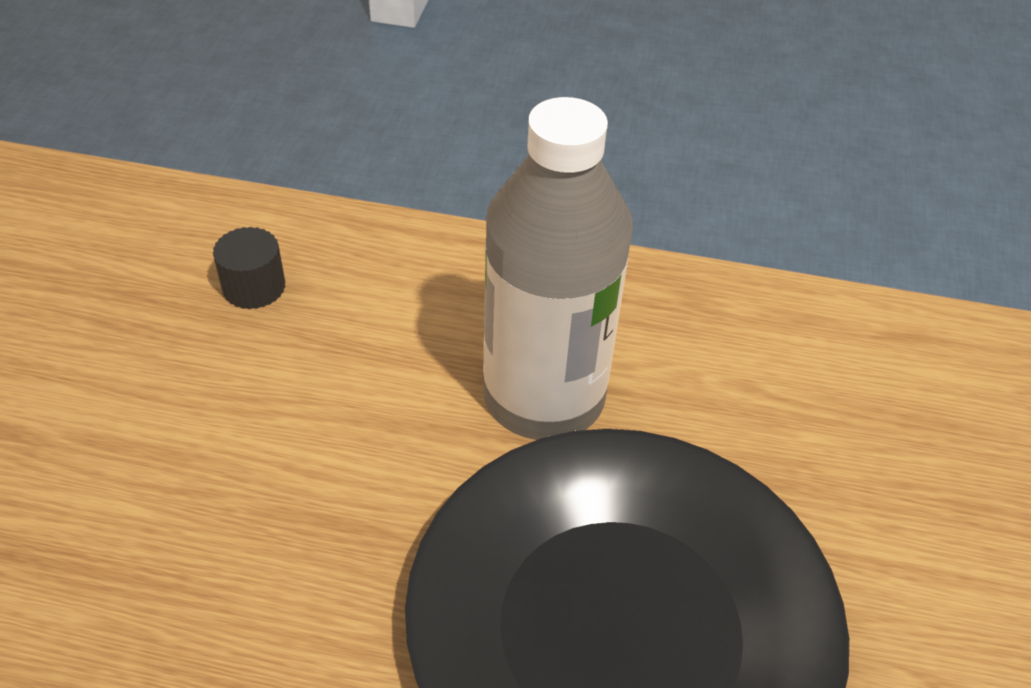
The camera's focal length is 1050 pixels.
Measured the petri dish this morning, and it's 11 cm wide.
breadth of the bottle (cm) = 5.9
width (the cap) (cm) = 3.3
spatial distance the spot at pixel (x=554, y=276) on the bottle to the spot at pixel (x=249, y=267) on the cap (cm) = 19
